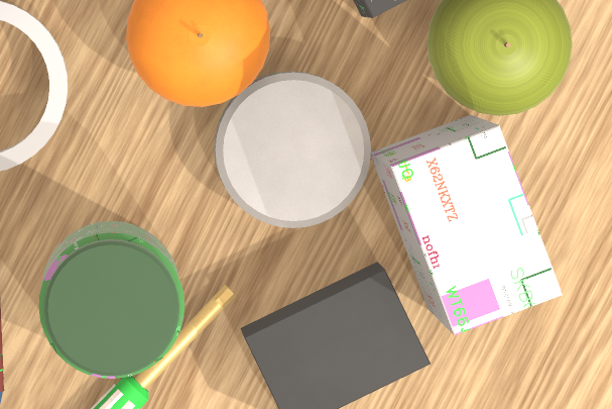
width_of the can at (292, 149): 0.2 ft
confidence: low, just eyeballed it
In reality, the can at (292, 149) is 0.3 ft wide.
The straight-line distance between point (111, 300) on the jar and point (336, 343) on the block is 0.5 ft.
